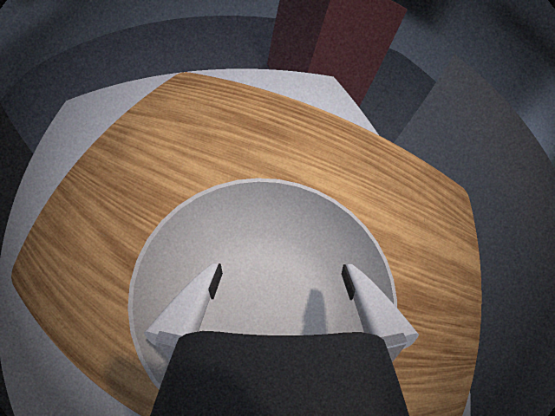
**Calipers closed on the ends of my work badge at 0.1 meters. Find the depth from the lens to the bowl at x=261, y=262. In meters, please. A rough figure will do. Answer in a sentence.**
I'd estimate 0.15 meters.

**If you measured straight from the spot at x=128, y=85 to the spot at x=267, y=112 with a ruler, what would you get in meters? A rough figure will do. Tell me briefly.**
About 0.24 meters, straight-line.

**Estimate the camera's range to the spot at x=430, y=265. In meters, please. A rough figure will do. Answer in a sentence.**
The spot at x=430, y=265 sits about 0.18 meters away.

